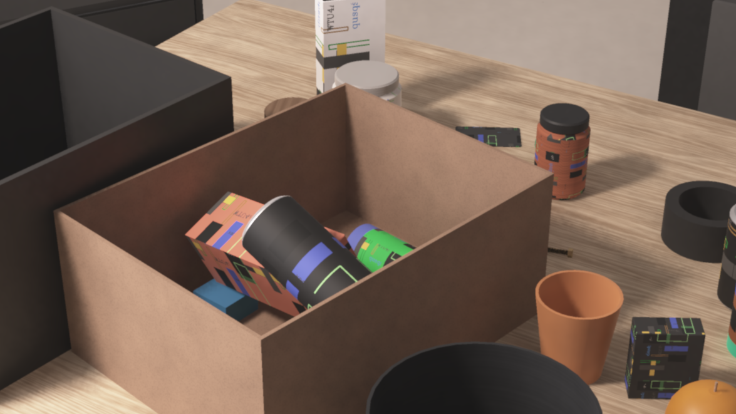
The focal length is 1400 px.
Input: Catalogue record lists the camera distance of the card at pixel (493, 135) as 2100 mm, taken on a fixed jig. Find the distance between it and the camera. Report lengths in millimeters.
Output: 2100 mm
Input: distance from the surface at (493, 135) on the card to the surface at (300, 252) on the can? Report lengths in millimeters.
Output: About 724 mm
